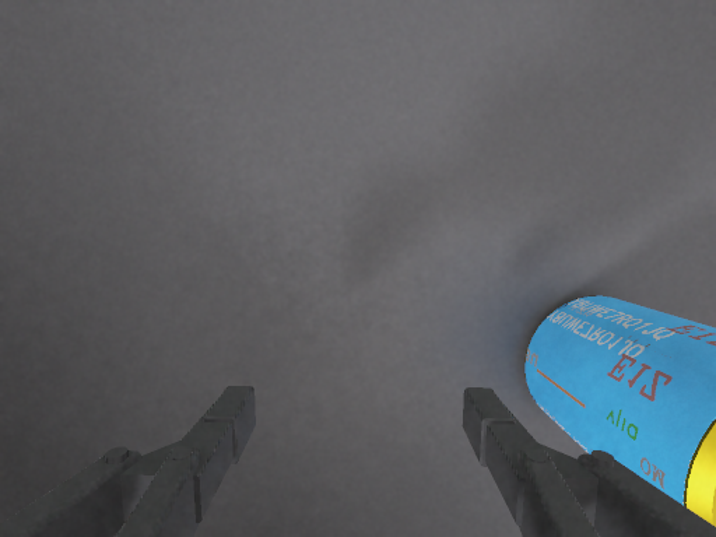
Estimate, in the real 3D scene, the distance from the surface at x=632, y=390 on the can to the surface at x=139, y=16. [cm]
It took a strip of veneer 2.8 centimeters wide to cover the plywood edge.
26.2
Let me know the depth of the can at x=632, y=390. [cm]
14.5
